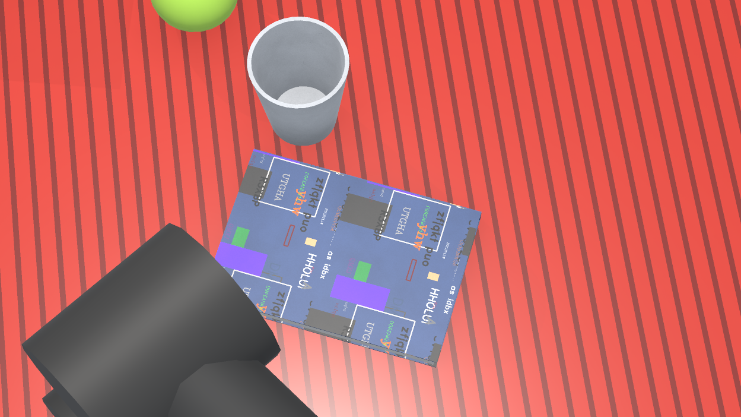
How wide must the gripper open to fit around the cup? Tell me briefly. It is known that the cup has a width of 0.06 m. The width across the cup works out to 0.06 m.
